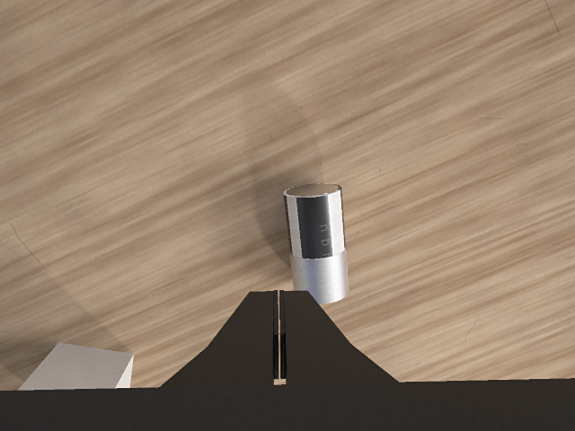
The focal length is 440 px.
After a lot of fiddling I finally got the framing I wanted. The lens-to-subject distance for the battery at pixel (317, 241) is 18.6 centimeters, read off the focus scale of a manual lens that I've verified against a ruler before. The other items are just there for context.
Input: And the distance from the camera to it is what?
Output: Relative to the camera, the battery at pixel (317, 241) sits at a depth of 18.6 centimeters.
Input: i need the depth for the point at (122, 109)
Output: The distance between the lens and the point at (122, 109) is 19.4 centimeters.
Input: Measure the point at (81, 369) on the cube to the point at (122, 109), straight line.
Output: Taking depth into account, the point at (81, 369) on the cube and the point at (122, 109) are 12.4 centimeters apart.
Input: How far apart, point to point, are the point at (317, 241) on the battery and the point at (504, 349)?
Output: From the point at (317, 241) on the battery to the point at (504, 349) it is 12.8 centimeters.
